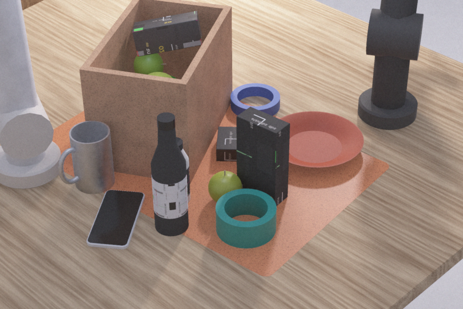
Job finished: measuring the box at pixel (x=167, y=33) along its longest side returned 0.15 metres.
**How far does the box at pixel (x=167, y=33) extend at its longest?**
0.15 metres.

